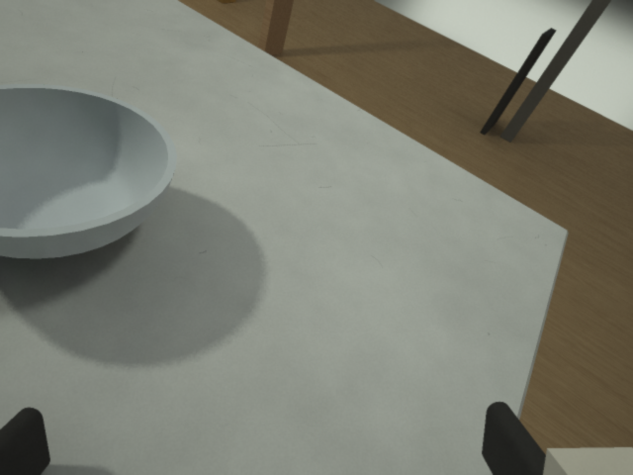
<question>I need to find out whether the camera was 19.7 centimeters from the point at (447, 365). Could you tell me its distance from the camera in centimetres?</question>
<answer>15.5</answer>
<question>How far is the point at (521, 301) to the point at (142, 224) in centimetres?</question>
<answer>17.4</answer>
